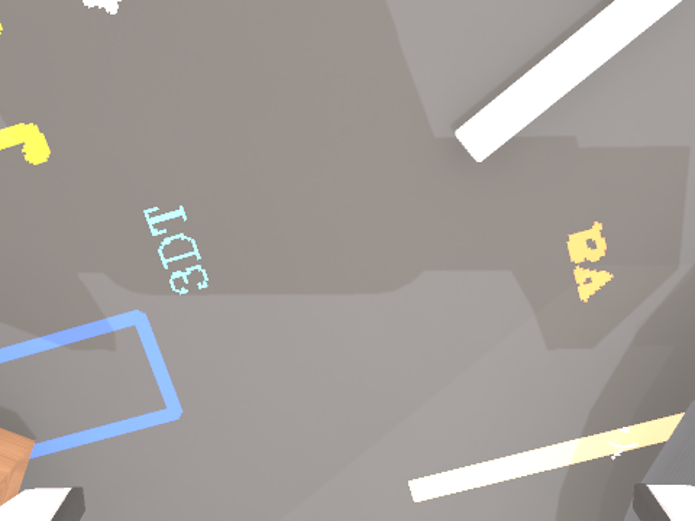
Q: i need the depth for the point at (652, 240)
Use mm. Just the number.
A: 145
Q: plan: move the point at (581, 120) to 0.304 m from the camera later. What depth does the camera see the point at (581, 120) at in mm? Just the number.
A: 140
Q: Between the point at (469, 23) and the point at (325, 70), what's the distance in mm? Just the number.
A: 27
